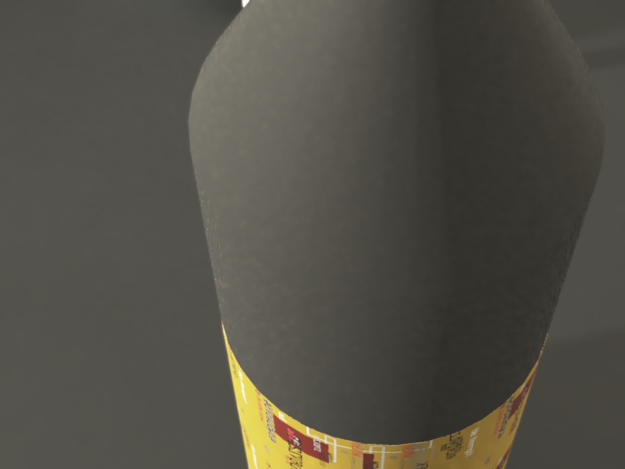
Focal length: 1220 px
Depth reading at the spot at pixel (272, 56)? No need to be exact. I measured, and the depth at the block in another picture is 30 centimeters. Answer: 23 centimeters.
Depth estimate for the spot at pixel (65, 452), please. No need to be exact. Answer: 47 centimeters.
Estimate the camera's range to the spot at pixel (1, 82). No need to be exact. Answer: 56 centimeters.
